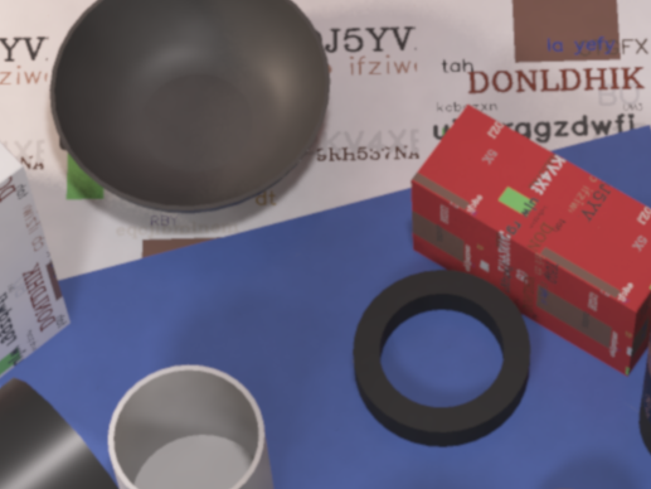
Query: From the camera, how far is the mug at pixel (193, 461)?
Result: 1.72 m
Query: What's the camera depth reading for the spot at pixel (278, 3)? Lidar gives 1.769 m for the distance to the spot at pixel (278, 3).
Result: 1.769 m
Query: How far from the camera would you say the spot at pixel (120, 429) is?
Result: 1.603 m
